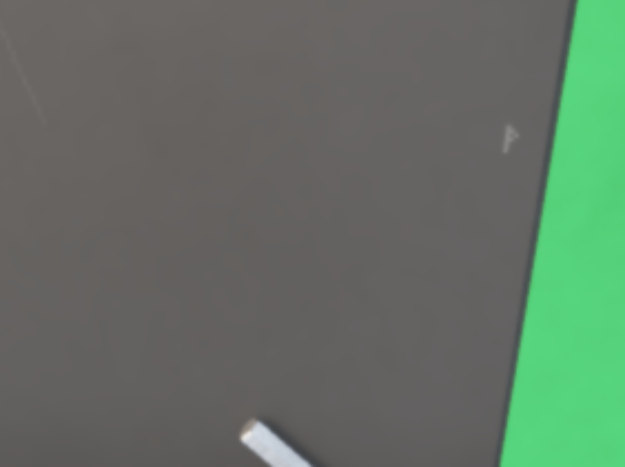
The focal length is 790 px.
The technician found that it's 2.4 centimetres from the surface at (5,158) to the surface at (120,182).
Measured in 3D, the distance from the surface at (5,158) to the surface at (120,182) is 2.4 centimetres.
